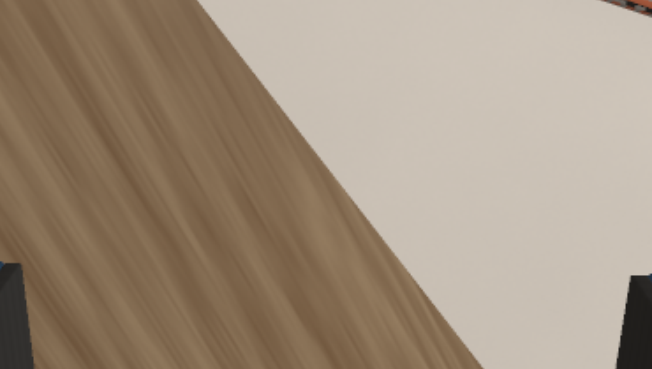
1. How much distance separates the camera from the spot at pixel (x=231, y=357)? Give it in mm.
159 millimeters
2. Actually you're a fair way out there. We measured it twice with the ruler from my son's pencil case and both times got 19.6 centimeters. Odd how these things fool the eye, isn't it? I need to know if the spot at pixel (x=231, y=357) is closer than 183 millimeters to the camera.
no
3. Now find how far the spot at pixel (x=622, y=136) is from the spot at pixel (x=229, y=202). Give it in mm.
82 millimeters
